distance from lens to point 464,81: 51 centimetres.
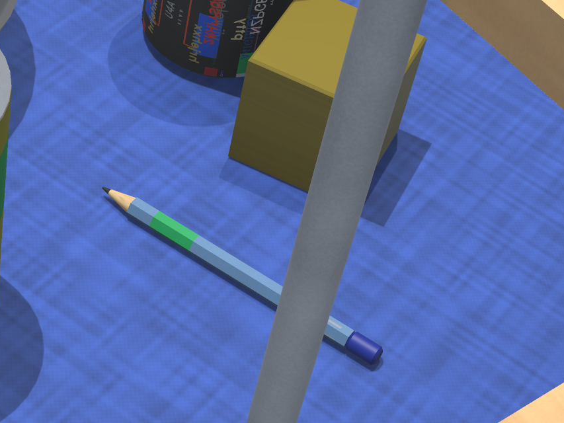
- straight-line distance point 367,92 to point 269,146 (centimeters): 21.9
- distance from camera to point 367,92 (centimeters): 23.9
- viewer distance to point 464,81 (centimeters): 51
